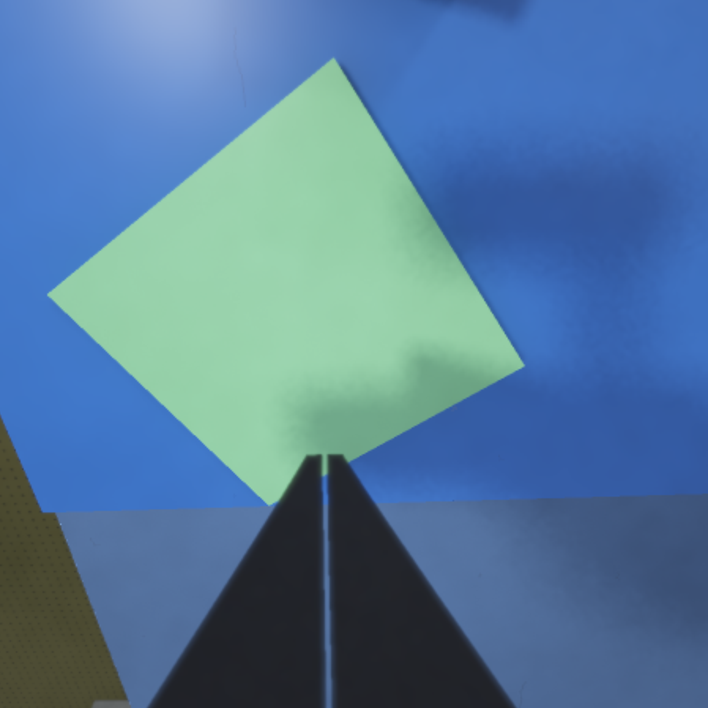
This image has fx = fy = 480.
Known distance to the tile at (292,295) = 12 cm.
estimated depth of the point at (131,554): 17 cm
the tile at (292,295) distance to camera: 12 cm
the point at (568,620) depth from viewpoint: 20 cm
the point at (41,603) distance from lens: 126 cm
